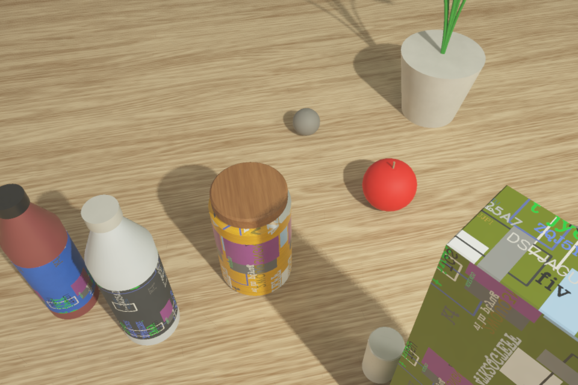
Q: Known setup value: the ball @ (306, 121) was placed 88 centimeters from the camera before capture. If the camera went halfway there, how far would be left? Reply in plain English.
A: Going by the figure you gave, it's 44 centimeters.
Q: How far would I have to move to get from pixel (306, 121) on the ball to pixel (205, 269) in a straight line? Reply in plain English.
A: I get 31 centimeters.
